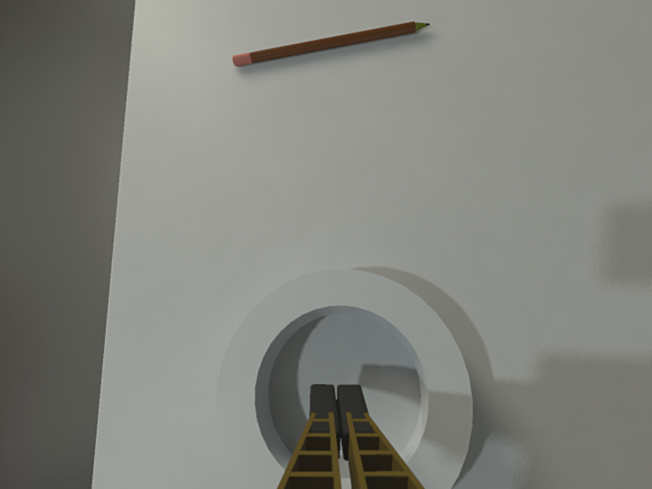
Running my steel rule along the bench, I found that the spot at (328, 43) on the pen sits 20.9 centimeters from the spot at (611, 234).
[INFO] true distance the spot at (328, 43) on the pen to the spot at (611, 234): 20.9 centimeters
